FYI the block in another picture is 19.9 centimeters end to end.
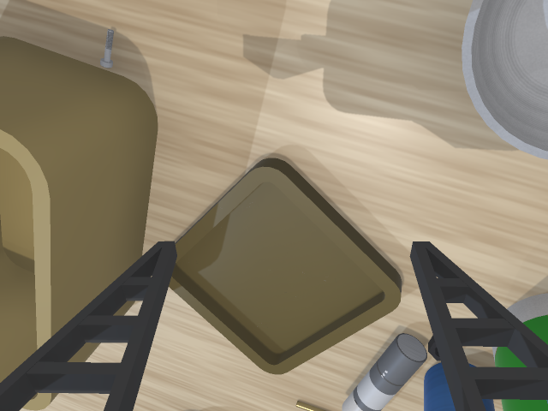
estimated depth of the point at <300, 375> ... 28.8 centimeters
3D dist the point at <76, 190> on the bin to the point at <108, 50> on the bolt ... 7.6 centimeters
